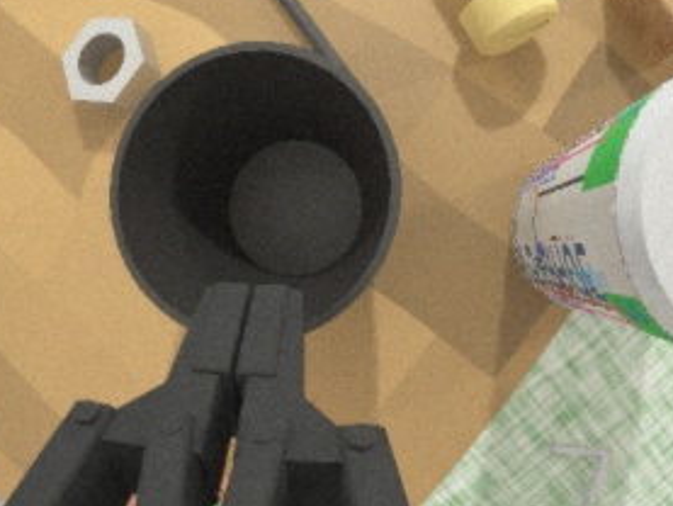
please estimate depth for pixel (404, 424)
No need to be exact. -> I'd estimate 0.23 m.
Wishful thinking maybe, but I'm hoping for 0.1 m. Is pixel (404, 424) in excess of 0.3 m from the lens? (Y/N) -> N
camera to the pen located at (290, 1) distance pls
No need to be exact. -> Its depth is about 0.22 m.
